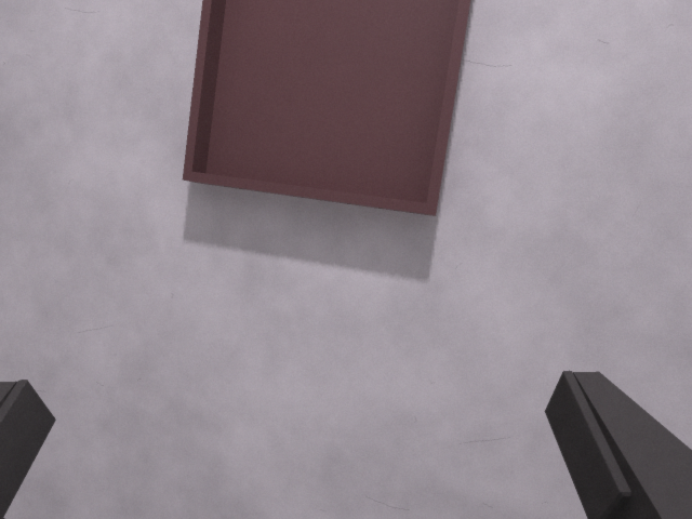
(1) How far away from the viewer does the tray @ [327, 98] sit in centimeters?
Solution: Roughly 32 cm.
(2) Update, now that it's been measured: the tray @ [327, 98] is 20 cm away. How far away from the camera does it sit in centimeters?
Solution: 20 cm.
